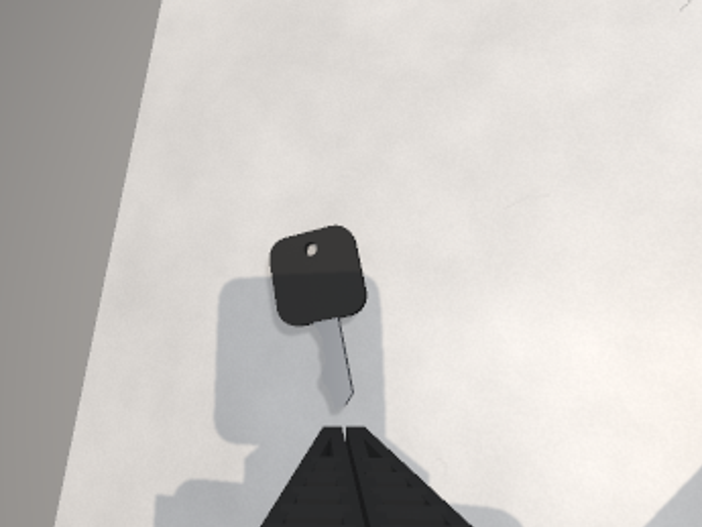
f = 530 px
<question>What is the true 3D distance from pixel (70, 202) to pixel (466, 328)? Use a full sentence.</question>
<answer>Pixel (70, 202) and pixel (466, 328) are 1.001m apart.</answer>
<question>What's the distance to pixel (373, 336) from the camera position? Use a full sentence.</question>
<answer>The camera is separated from pixel (373, 336) by 0.155m.</answer>
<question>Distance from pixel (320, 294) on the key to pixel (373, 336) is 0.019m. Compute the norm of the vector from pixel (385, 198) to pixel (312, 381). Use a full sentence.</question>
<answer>Between pixel (385, 198) and pixel (312, 381), the distance is 0.057m.</answer>
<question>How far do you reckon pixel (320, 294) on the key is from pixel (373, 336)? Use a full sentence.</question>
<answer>In the real scene, pixel (320, 294) on the key and pixel (373, 336) are separated by 0.019m, point to point.</answer>
